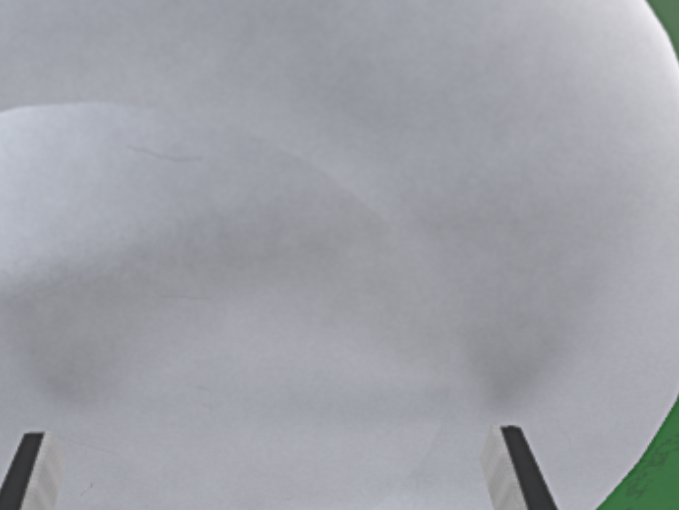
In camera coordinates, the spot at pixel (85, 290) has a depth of 10 centimeters.
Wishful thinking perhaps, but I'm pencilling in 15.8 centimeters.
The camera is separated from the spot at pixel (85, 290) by 10 centimeters.
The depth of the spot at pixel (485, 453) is 11.9 centimeters.
